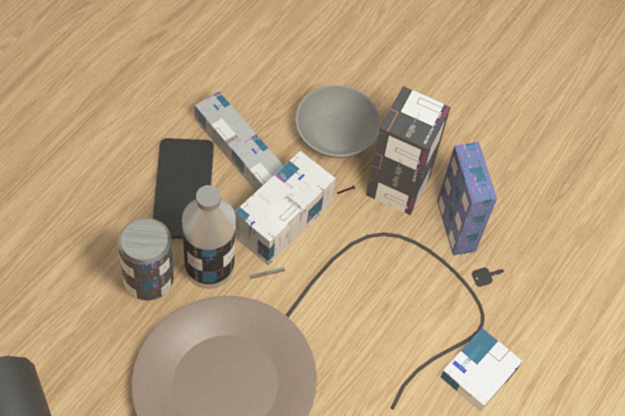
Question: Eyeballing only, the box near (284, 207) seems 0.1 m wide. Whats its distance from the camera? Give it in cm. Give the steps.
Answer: True span ≈ 8.7 cm
Edge pixels: (263, 185), (305, 228)
Span in pixels = √((305 − 263)² + (228 − 185)²) = 60 px
Focal length ≈ 1230 px
Distance = focal length × true span / span in pixels = 1230 × 8.7 / 60 = 178.3 cm
